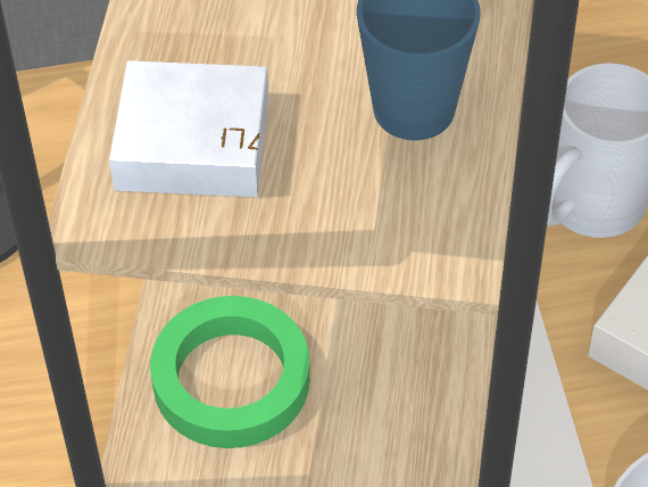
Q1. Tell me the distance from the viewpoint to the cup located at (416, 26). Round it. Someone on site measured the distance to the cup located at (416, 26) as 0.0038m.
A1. 0.0038m can't be right. It looks like about 1.06m.

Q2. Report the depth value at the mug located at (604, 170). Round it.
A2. Roughly 1.32m

